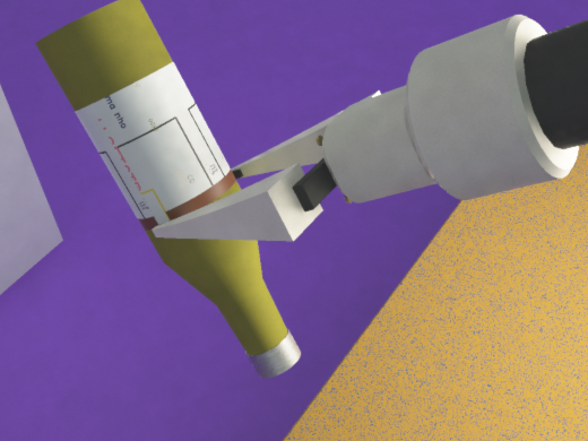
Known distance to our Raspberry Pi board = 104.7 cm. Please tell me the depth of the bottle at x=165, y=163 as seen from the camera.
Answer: The distance from the camera to the bottle at x=165, y=163 is 40.7 cm.
